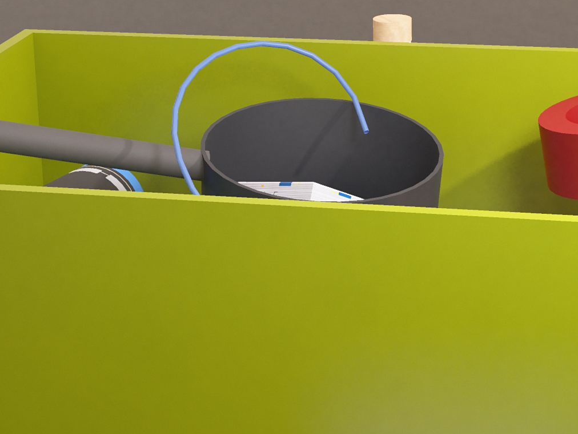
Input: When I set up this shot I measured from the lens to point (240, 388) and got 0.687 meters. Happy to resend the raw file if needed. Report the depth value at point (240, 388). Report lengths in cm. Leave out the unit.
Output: 68.7
